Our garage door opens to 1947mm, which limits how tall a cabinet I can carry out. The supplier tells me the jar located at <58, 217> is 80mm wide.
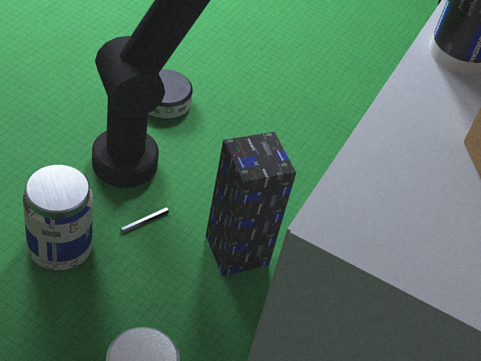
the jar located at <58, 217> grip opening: 80mm
